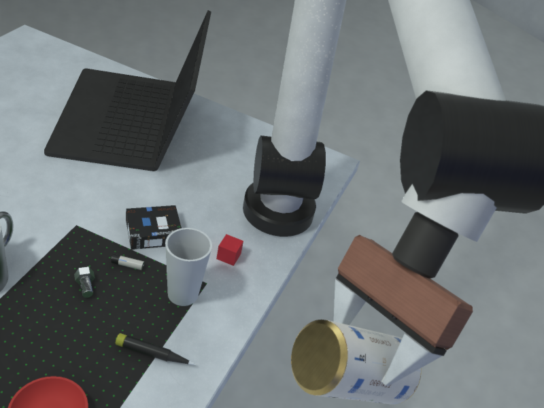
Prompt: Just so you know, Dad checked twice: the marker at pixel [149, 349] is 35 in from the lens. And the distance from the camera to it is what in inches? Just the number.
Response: 35

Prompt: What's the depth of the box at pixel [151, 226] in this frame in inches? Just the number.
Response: 41.3

